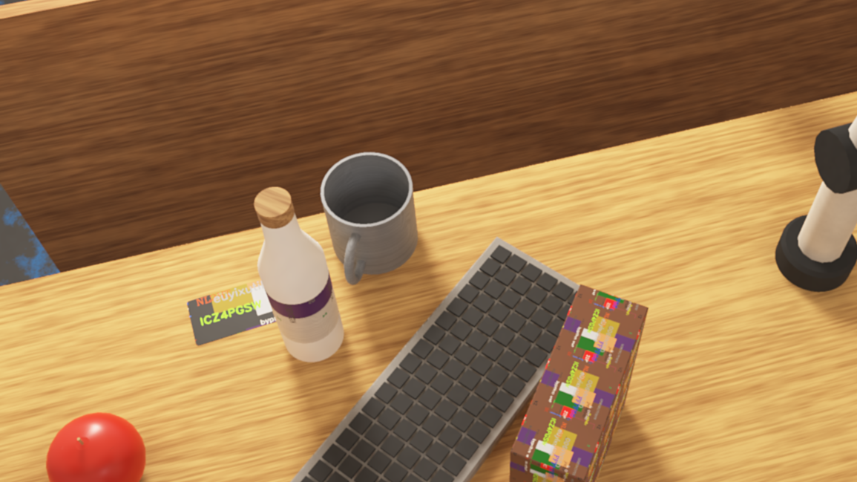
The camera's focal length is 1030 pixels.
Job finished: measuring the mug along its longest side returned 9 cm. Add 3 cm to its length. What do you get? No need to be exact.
12 cm
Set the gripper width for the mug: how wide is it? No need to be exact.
6 cm
